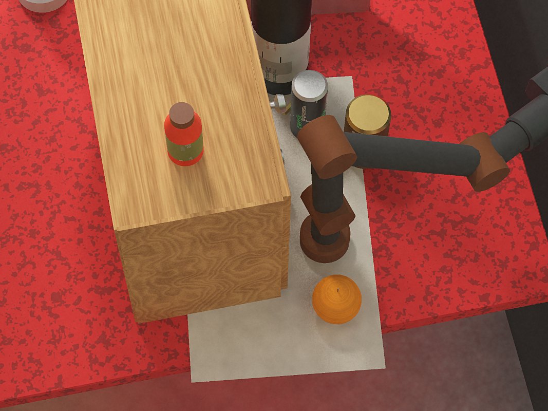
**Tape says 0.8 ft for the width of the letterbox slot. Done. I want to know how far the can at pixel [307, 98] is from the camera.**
Close to 7 ft.

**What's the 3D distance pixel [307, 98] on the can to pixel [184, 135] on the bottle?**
The distance is about 1.2 ft.

